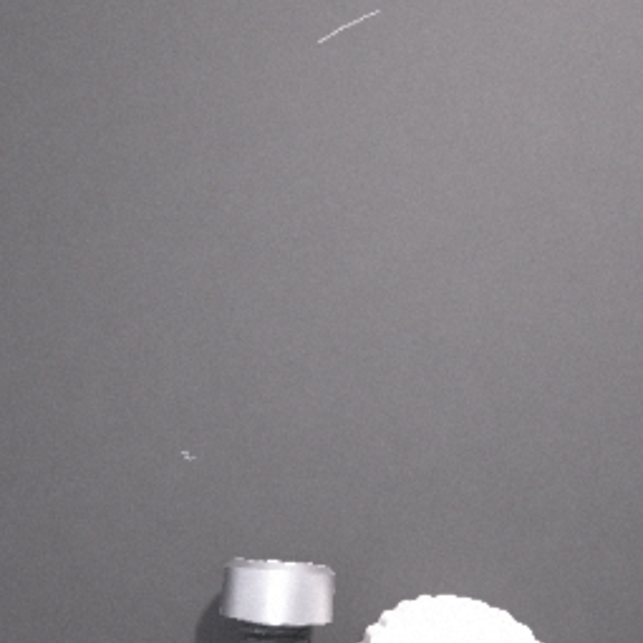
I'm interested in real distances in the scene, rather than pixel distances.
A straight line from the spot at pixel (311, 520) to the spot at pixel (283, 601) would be 38 millimetres long.
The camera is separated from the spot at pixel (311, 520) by 204 millimetres.
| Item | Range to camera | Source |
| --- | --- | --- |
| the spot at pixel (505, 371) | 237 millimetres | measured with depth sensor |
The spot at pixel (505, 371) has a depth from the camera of 237 millimetres.
